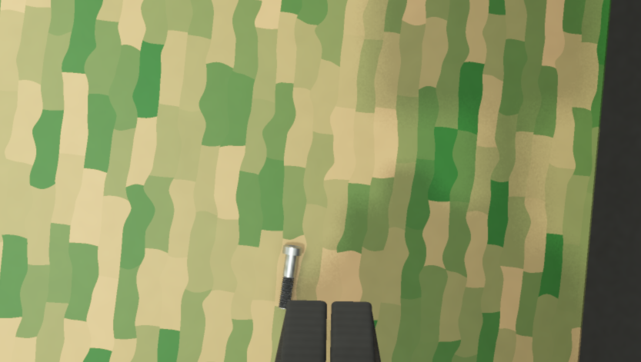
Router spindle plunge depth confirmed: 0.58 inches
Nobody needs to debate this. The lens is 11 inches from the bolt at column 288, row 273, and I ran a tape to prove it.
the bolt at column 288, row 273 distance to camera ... 11 inches
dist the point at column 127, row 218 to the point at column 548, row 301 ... 8.2 inches
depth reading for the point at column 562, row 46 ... 12.1 inches
